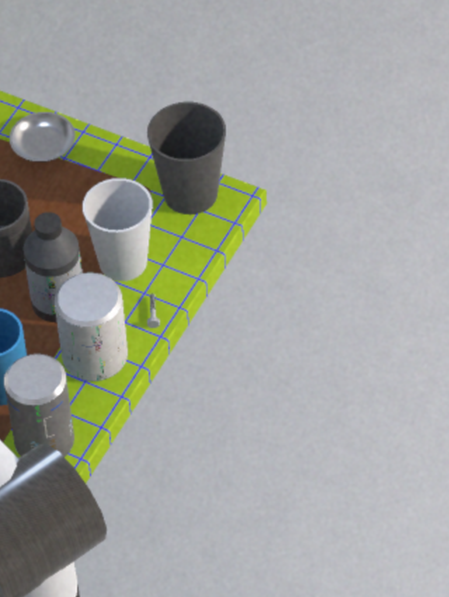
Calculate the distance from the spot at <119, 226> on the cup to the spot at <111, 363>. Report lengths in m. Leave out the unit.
0.19
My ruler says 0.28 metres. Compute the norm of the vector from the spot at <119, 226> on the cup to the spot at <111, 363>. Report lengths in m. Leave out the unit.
0.28
